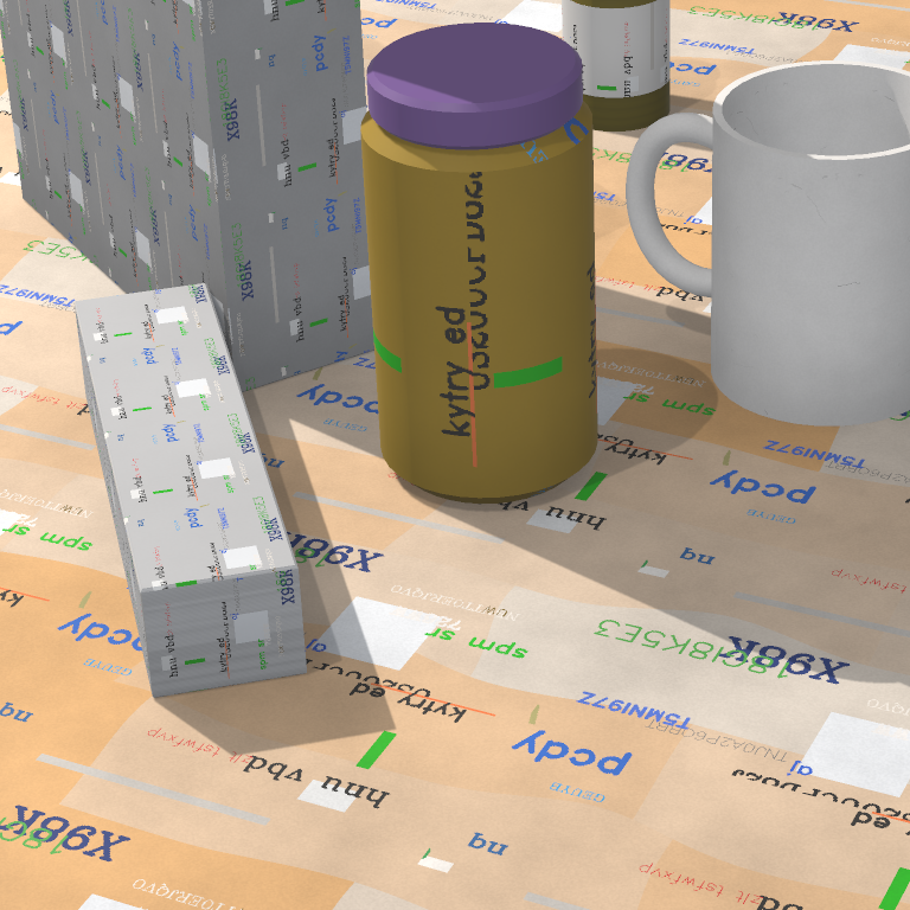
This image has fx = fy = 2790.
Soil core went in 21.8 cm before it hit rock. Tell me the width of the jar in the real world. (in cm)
7

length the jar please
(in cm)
15.1

